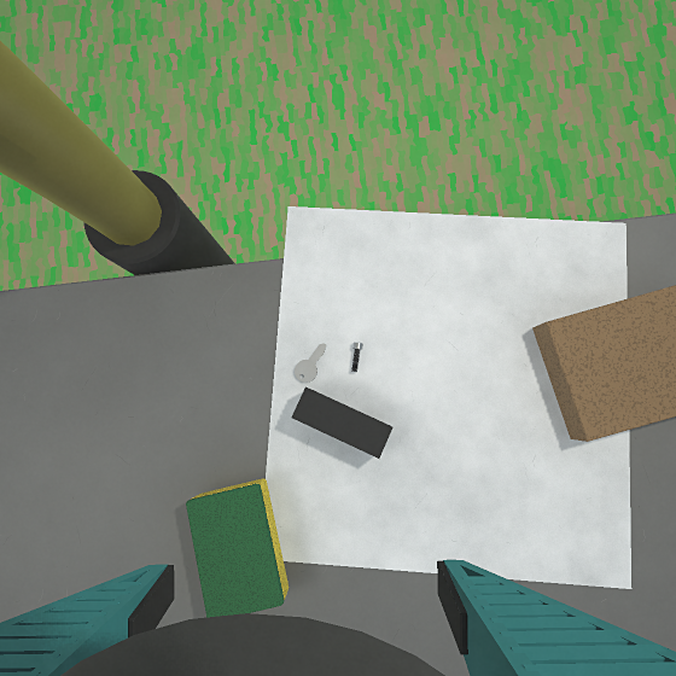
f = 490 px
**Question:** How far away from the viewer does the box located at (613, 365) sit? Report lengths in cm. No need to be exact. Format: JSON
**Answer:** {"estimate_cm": 40}

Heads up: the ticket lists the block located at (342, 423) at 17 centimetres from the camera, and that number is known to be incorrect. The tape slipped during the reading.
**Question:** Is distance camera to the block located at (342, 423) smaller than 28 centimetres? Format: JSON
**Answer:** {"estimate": false}

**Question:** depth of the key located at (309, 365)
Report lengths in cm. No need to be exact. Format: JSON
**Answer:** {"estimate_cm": 44}

